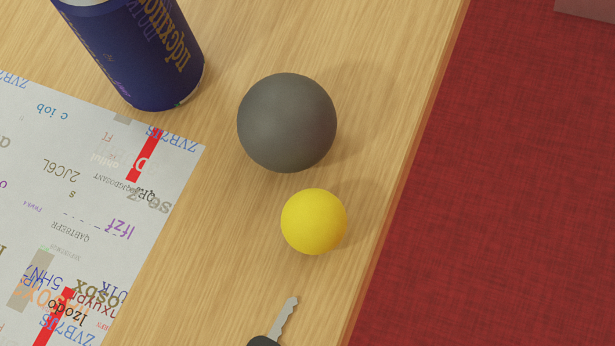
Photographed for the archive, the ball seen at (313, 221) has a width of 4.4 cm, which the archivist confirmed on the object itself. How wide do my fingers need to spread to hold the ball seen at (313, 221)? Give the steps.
Real size = 4.4 cm (your figure)
So the width is 4.4 cm.
